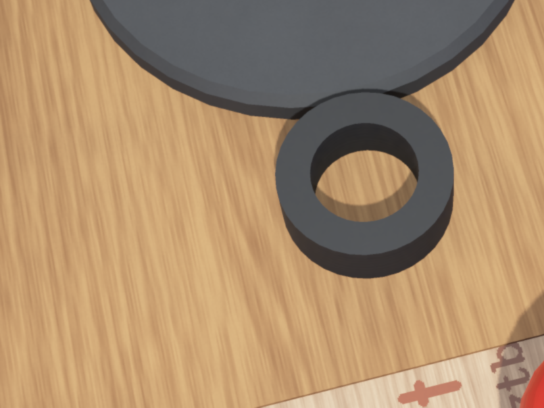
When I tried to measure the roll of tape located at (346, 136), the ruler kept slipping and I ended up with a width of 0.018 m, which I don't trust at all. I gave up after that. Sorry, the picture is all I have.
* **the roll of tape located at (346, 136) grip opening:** 0.052 m.
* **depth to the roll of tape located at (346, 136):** 0.469 m.
